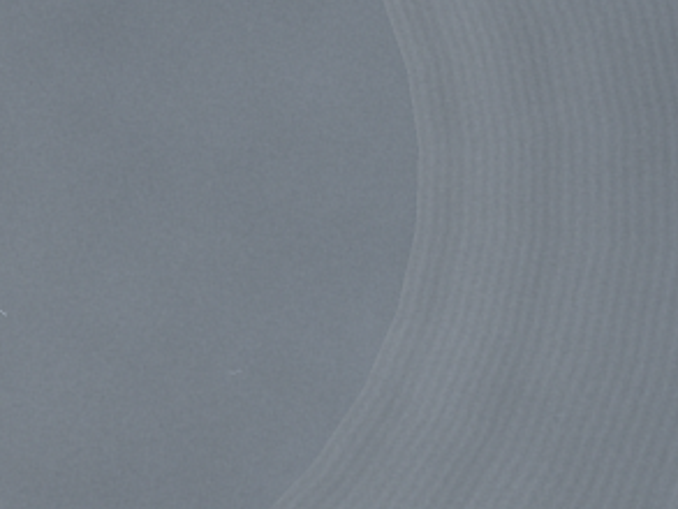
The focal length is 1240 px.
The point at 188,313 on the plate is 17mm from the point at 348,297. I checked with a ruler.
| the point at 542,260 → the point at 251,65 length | 39mm. |
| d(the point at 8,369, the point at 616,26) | 76mm. |
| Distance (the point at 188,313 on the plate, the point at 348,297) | 17mm. |
